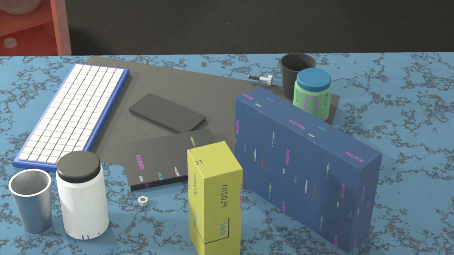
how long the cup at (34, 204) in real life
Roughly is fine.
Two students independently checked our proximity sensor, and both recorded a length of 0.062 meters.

~0.1 meters.

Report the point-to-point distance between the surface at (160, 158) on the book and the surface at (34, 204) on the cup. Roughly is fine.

~0.3 meters.

